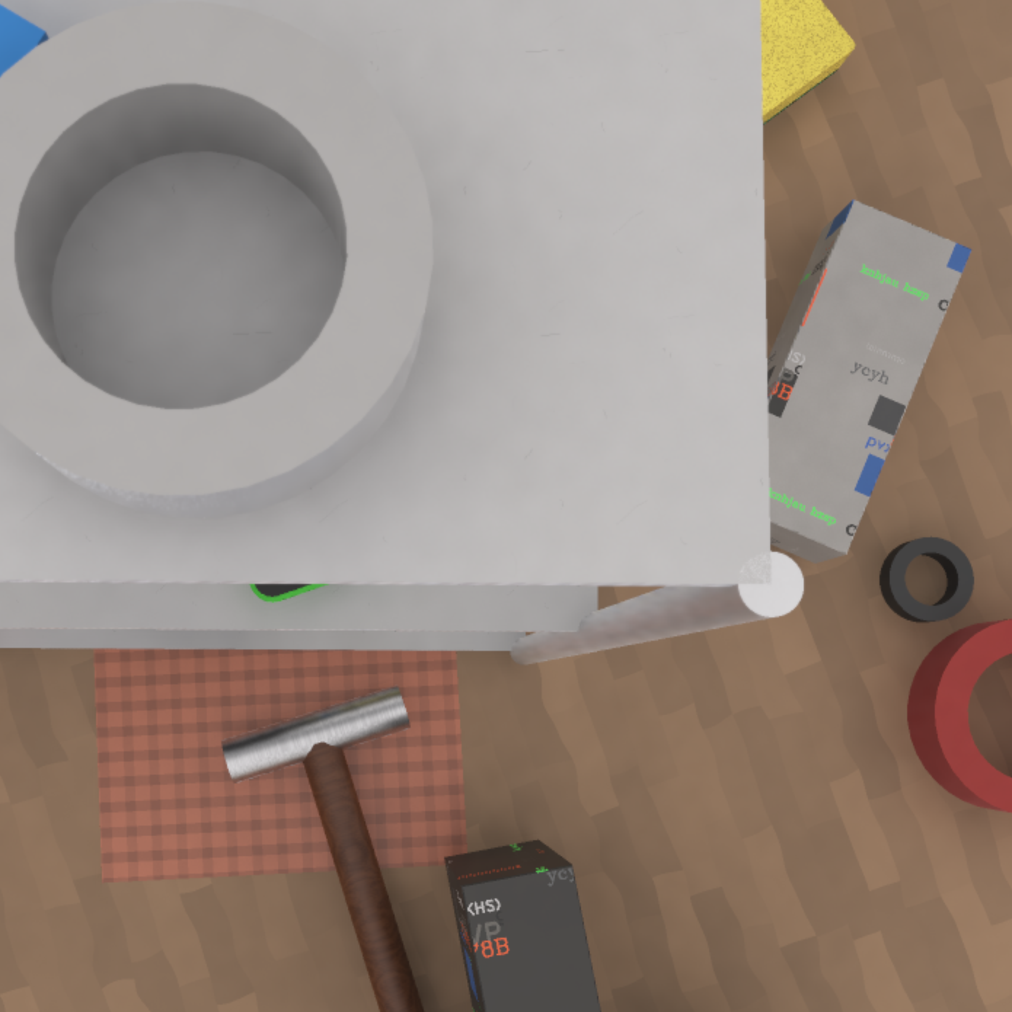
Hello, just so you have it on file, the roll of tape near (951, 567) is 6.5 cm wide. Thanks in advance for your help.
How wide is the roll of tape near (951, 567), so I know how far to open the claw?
6.5 cm.
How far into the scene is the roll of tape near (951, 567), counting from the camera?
118.2 cm.
